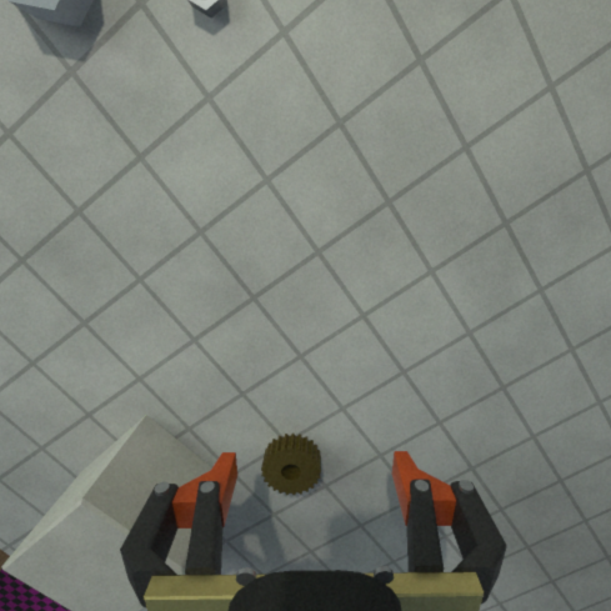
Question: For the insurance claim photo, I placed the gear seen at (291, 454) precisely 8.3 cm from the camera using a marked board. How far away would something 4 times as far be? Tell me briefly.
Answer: That would be 33.2 cm.

